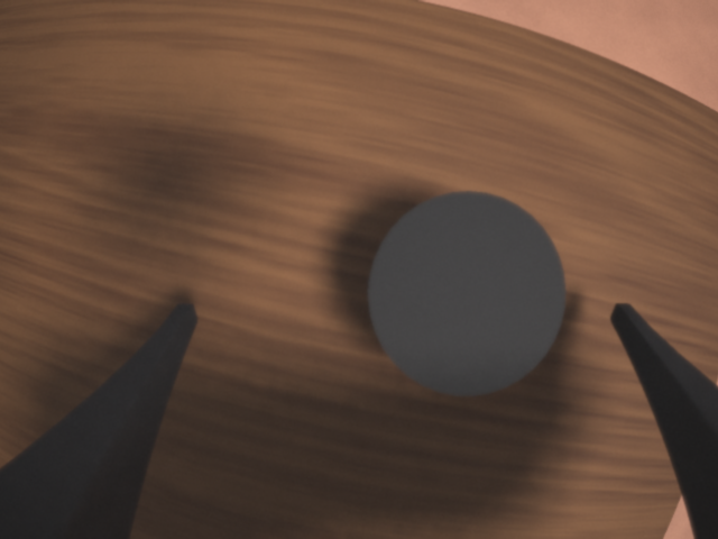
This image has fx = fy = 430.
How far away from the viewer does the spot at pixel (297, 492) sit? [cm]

I'd say 11.4cm.

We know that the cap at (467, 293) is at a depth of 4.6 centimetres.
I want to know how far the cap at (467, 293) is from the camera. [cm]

It's 4.6cm.

